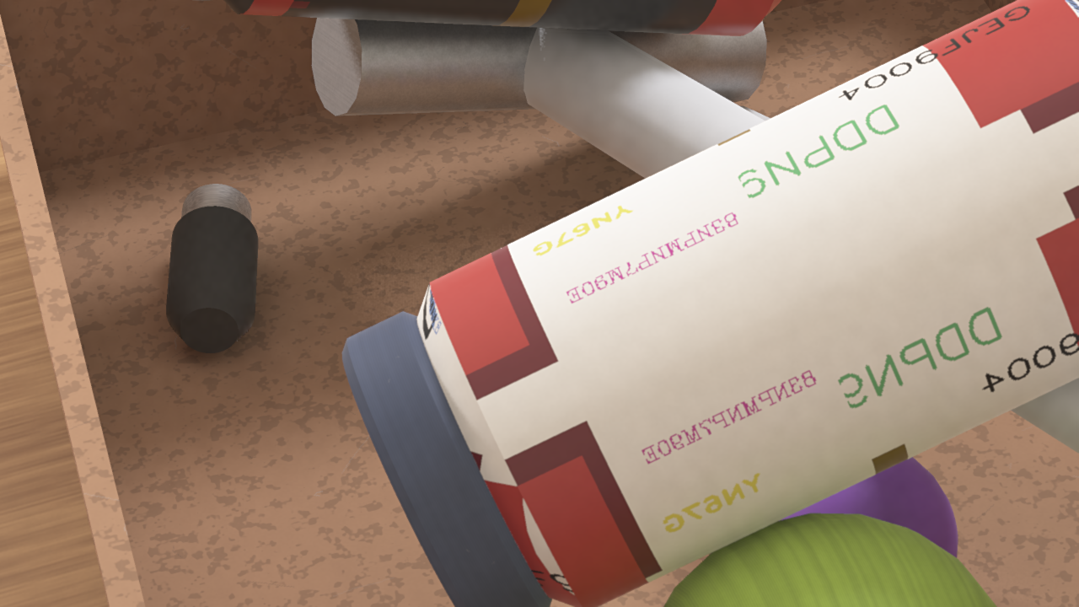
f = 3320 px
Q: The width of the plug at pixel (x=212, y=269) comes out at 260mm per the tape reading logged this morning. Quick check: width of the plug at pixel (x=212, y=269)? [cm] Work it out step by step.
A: 260mm can't be right, so I'll go by the picture.
Distance: about 77.1 cm
Opposite edges: (170, 266), (256, 270)
Size in the image = sqrt((256 - 170)^2 + (270 - 266)^2) = 86 px
Real size = distance * size in the image / focal length = 77.1 * 86 / 3320 = 2.0 cm
